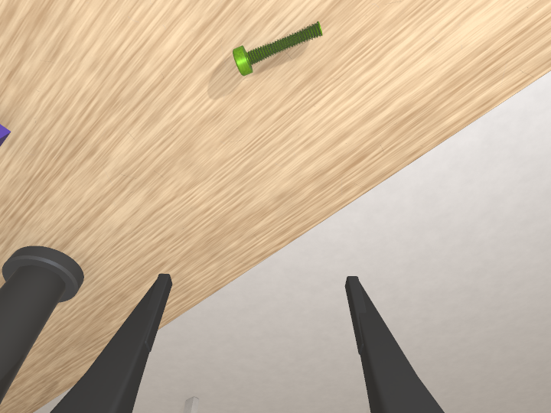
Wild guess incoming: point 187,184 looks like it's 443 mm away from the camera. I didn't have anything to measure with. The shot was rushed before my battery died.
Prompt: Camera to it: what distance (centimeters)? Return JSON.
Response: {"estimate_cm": 36.4}

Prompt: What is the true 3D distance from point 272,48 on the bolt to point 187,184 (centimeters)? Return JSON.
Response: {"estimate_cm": 17.1}

